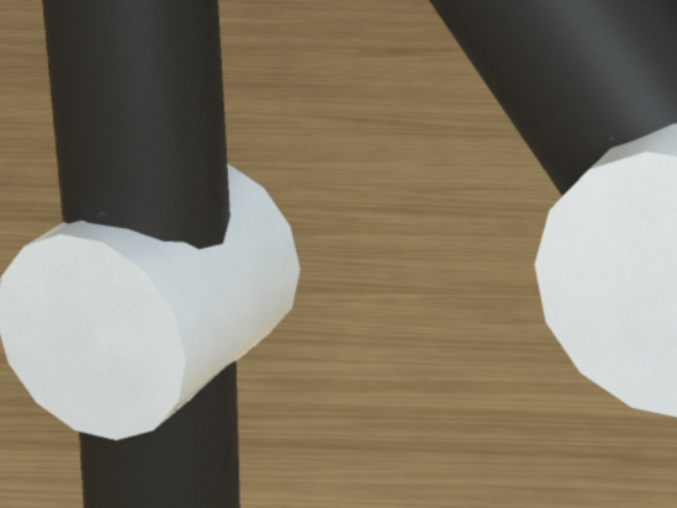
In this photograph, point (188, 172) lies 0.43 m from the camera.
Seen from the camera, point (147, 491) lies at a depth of 0.458 m.
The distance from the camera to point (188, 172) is 0.43 m.
